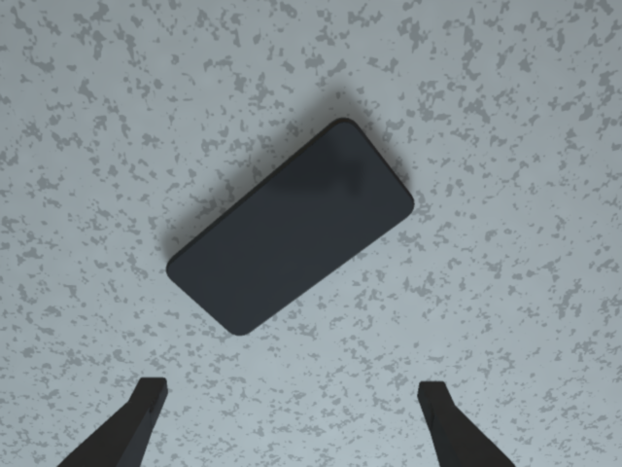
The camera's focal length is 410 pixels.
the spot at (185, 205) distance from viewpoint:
24.5 cm
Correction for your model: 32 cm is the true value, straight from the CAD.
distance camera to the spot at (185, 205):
32 cm
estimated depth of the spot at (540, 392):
40.1 cm
